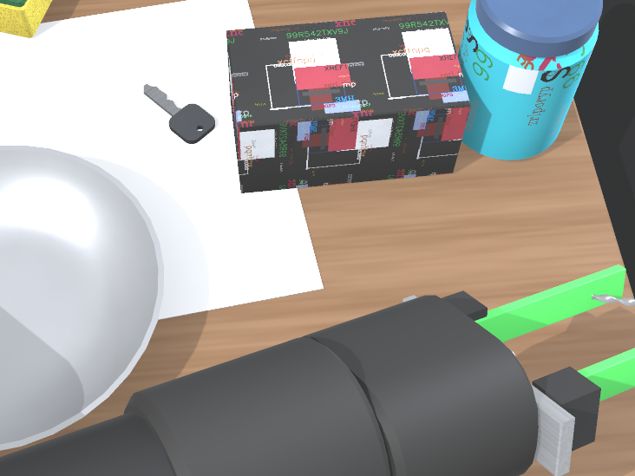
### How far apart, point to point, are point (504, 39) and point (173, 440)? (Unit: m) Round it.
0.31

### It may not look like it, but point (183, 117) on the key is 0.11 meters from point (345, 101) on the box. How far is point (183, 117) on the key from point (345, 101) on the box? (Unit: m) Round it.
0.11

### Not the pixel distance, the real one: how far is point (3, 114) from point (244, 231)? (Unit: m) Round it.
0.16

